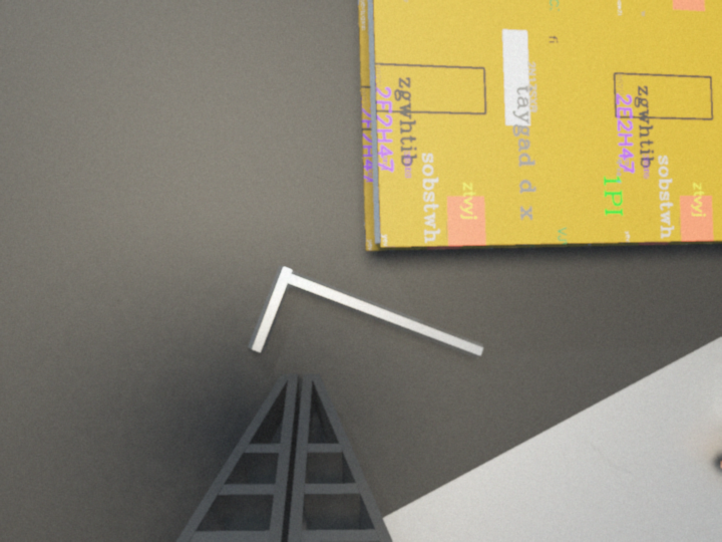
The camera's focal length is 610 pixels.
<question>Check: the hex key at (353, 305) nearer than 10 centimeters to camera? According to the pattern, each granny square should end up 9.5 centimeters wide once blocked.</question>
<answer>No.</answer>
